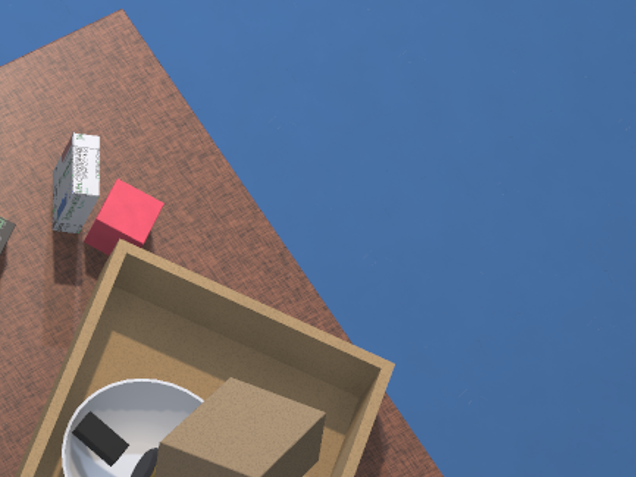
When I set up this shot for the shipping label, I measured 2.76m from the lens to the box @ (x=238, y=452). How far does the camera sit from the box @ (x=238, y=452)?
2.76m.

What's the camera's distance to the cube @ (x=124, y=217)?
Approximately 2.91m.

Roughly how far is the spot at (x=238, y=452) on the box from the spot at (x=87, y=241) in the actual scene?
Approximately 0.26m.

